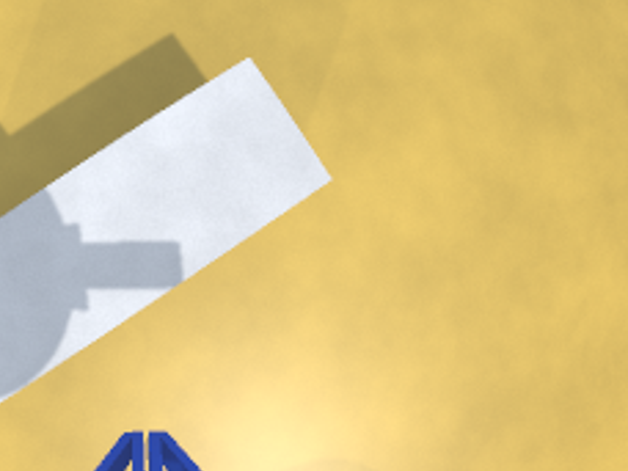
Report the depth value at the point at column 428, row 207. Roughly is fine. About 29 cm.
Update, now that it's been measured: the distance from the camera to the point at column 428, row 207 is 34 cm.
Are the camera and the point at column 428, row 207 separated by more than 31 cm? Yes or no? Yes.
